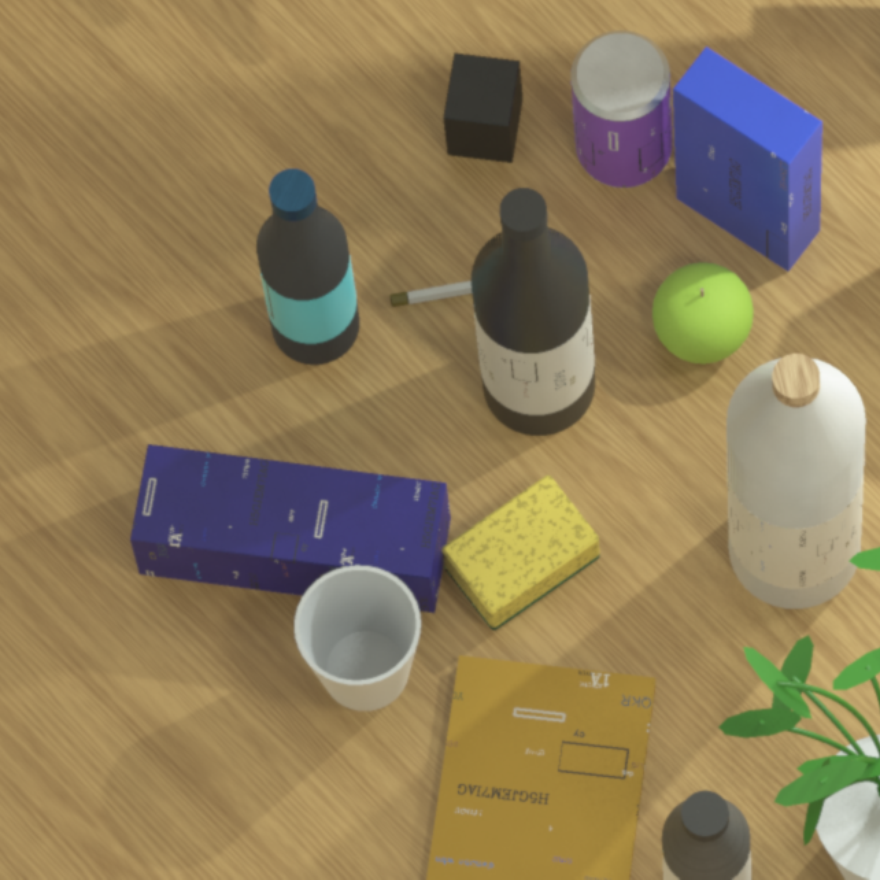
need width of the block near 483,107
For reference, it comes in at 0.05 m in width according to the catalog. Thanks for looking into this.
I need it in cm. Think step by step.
Real size = 5.0 cm (from the question)
There's nothing to calculate: the width is 5.0 cm.
